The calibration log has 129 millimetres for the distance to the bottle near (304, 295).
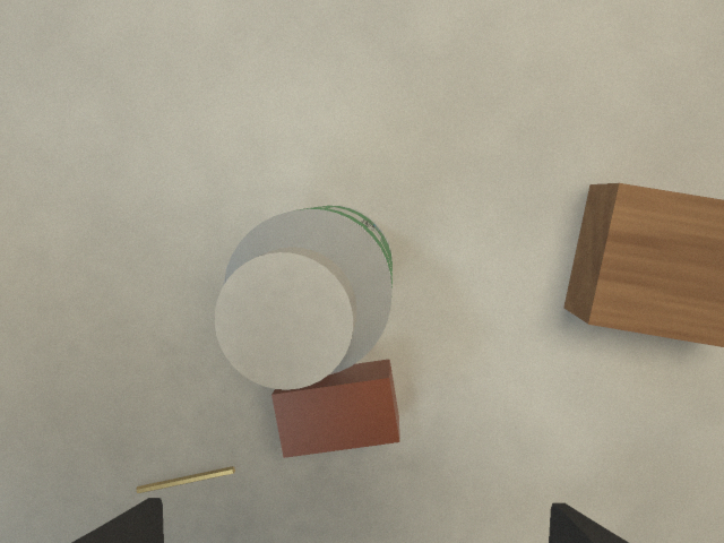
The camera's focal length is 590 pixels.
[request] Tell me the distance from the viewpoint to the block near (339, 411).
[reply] The camera is separated from the block near (339, 411) by 225 millimetres.
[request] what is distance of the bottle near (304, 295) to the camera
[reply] Seen from the camera, the bottle near (304, 295) lies at a depth of 129 millimetres.
